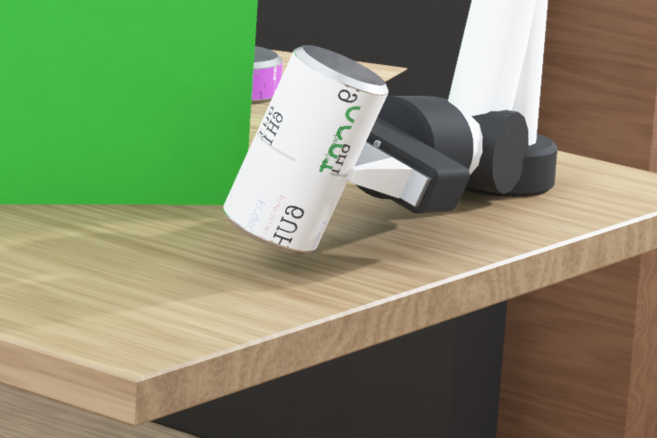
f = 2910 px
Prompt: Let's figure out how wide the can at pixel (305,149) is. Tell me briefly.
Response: The true width of the can at pixel (305,149) is 0.06 metres.

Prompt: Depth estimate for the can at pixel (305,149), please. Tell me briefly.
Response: Seen from the camera, the can at pixel (305,149) lies at a depth of 1.84 metres.

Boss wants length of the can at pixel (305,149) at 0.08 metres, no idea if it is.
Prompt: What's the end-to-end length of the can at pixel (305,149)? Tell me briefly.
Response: Along its longest axis, the can at pixel (305,149) measures 0.13 metres.

